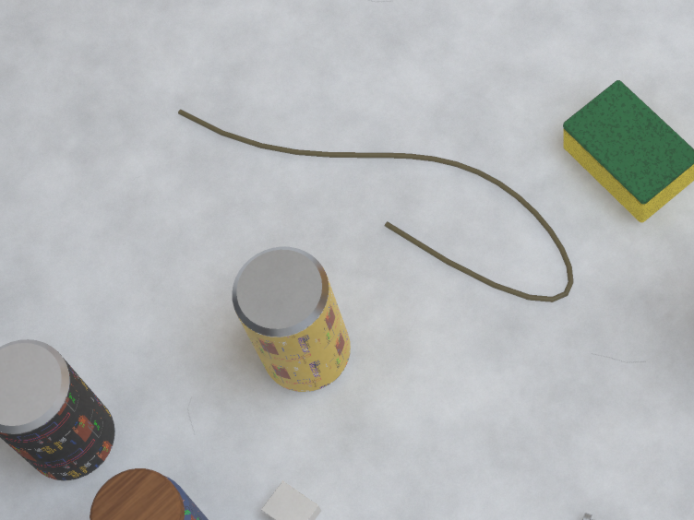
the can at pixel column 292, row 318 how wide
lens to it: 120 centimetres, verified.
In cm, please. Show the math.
Depth ≈ 120.0 cm, as given
Opposite edges: (250, 340), (334, 298)
Span in pixels = sqrt((334 - 250)^2 + (340 - 298)^2) = 94 px
Focal length ≈ 1540 px
True span = depth * span in pixels / focal length = 120.0 * 94 / 1540 = 7.3 cm
